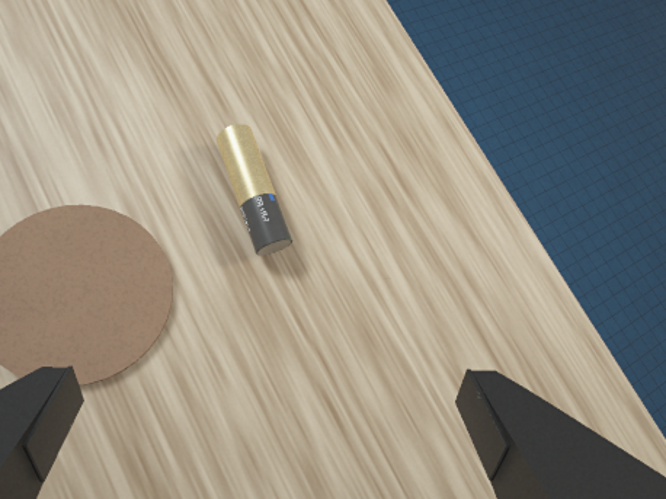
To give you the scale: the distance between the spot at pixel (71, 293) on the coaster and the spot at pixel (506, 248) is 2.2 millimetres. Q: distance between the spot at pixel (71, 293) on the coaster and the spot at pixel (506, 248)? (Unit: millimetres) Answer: I think there's been a mix-up: it looks like 252 millimetres, not 2.2 millimetres.
